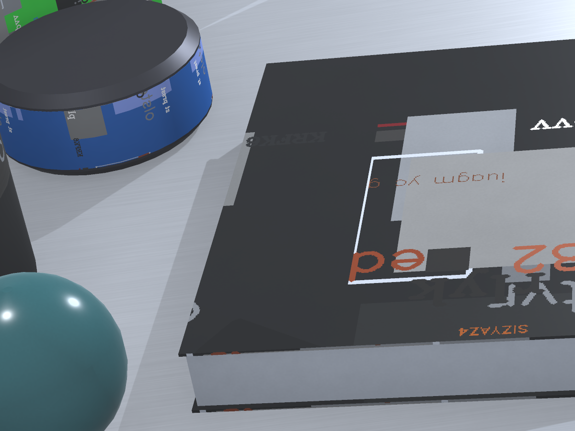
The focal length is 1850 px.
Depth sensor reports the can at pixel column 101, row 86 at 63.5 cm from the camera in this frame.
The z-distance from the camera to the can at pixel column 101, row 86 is 63.5 cm.
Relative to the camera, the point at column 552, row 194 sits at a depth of 55.4 cm.
